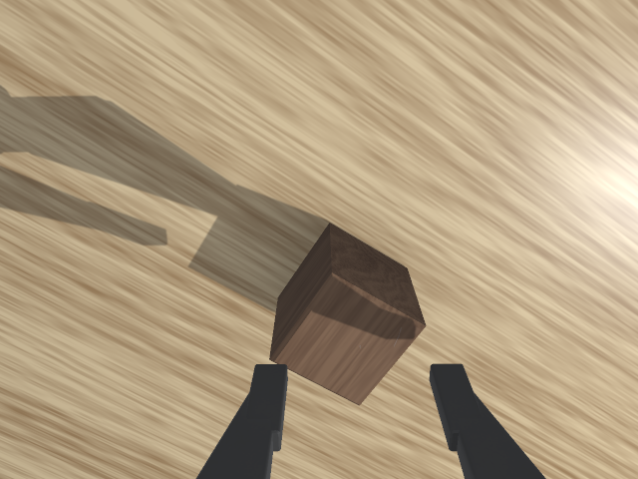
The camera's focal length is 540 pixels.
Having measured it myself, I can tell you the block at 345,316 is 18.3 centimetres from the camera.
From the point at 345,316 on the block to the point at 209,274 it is 7.3 centimetres.
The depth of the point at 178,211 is 21.8 centimetres.
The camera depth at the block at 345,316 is 18.3 centimetres.
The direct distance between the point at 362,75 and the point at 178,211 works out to 8.9 centimetres.
